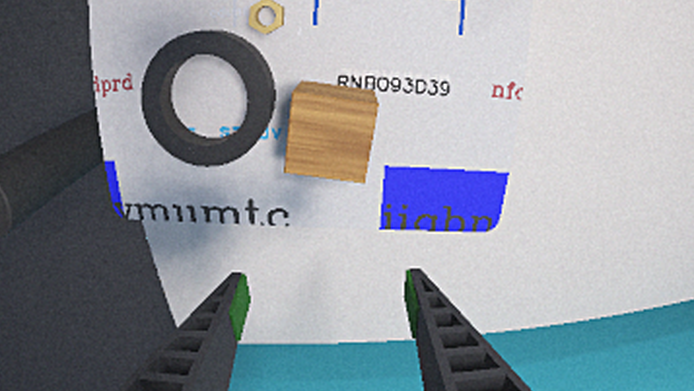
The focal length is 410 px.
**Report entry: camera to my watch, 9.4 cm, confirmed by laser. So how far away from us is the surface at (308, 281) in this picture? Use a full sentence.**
Seen from the camera, the surface at (308, 281) lies at a depth of 41.1 cm.

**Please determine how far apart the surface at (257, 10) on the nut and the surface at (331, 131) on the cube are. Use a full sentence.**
In the real scene, the surface at (257, 10) on the nut and the surface at (331, 131) on the cube are separated by 11.6 cm, point to point.

